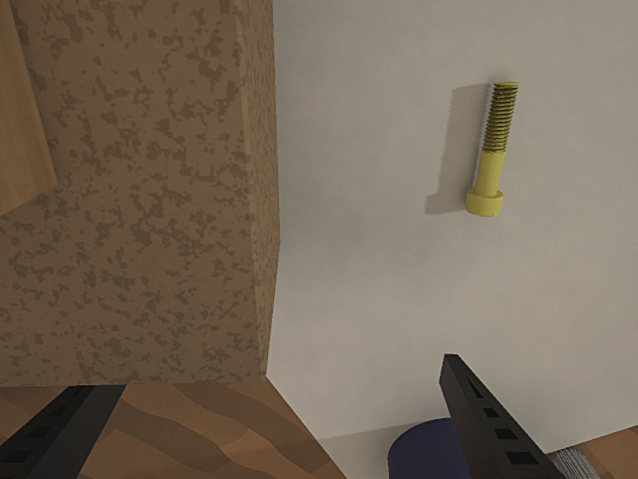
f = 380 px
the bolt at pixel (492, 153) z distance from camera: 12.9 cm
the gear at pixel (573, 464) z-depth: 21.4 cm
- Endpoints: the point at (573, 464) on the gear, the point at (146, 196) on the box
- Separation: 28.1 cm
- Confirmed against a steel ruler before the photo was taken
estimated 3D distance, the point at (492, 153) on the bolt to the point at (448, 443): 15.4 cm
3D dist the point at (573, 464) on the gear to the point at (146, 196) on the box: 28.1 cm
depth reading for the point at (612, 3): 12.5 cm
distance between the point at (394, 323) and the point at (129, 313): 13 cm
